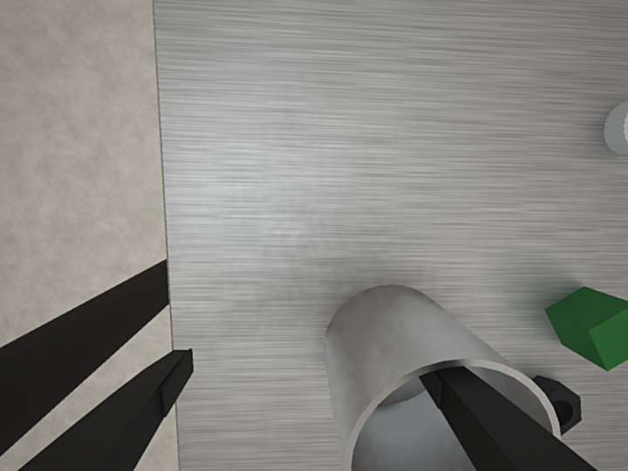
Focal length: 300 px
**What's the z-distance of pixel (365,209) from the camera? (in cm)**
19 cm

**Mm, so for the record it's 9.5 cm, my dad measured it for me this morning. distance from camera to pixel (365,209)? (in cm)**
9.5 cm

